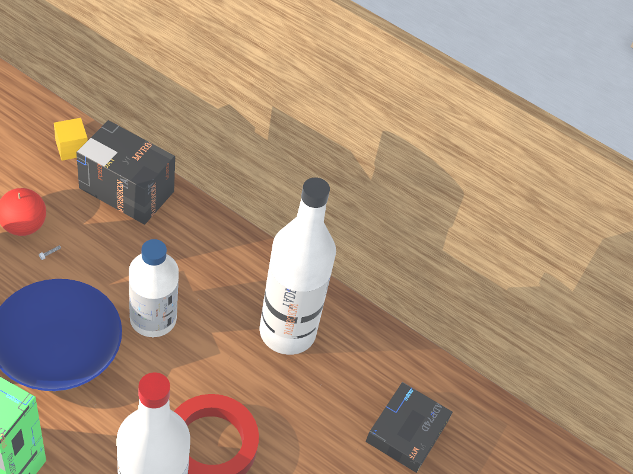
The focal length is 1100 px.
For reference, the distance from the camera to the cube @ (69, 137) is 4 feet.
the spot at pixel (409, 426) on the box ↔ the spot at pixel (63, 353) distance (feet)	1
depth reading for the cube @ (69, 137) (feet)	4
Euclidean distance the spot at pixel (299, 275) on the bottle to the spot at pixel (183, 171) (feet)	2
